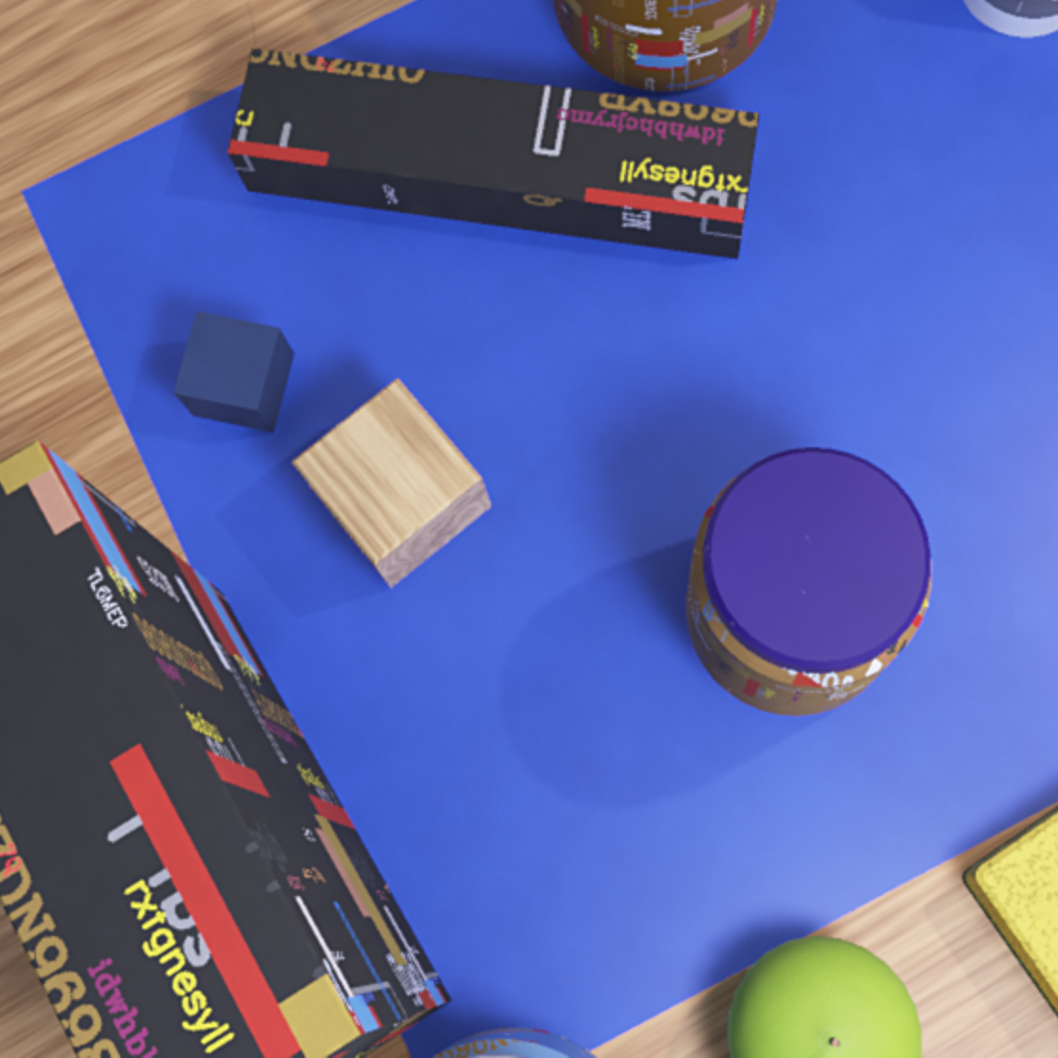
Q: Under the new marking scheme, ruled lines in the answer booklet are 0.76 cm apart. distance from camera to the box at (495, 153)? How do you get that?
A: Physical size ~ 18.8 cm
Opposite edges: (236, 116), (749, 186)
Size in pixels = sqrt((749 - 236)**2 + (186 - 116)**2) = 518 px
Focal length ~ 1850 px
Depth = focal length * physical size / size in pixels = 1850 * 18.8 / 518 = 67.1 cm
